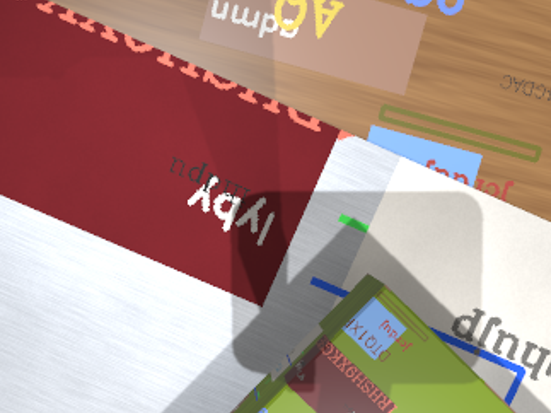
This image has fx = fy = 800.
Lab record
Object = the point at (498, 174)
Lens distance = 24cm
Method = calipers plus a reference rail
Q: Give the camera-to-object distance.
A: 24cm
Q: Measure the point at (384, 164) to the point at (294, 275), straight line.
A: 4.1cm
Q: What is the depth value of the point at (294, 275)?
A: 23.6cm
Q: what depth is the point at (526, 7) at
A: 23.9cm
